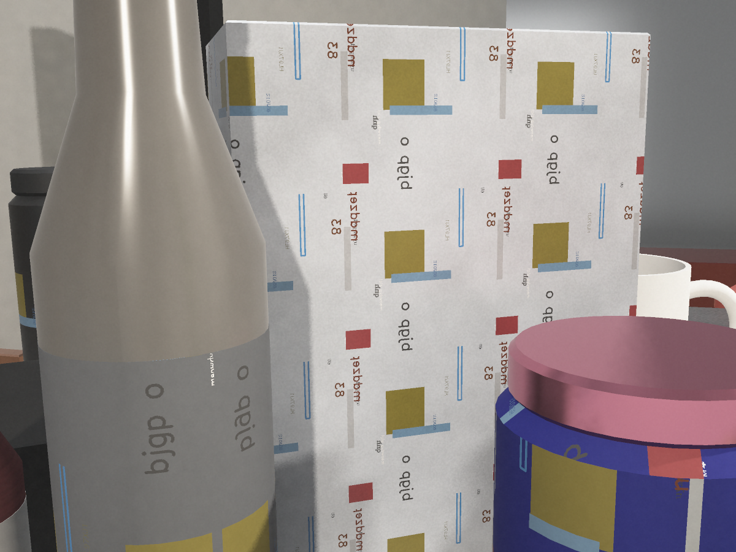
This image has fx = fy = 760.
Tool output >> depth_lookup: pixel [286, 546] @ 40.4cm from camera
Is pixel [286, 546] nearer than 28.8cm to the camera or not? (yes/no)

no

